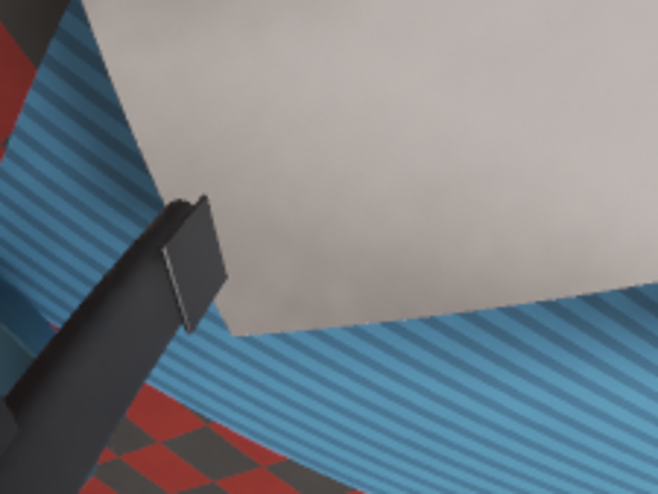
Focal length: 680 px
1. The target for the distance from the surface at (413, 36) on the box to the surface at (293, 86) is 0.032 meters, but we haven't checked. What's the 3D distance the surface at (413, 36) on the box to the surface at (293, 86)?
0.036 meters
